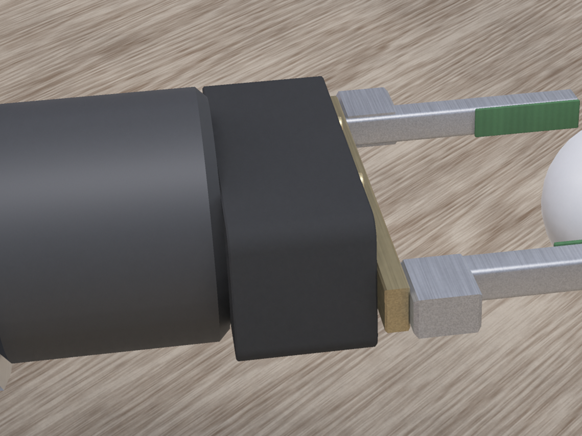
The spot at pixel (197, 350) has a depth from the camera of 21.6 in.
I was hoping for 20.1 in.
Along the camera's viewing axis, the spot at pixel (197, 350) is 21.6 in out.
